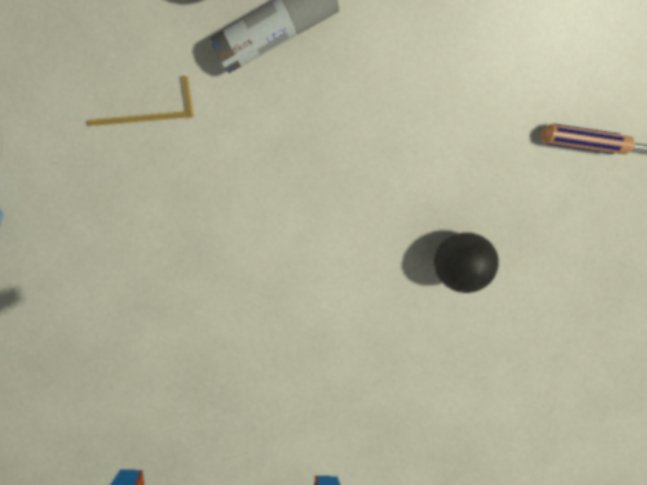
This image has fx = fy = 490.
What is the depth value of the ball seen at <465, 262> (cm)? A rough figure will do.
approximately 31 cm
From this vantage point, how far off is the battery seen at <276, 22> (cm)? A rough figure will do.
approximately 27 cm
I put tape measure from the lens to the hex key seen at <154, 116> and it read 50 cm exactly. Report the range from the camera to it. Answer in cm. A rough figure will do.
50 cm
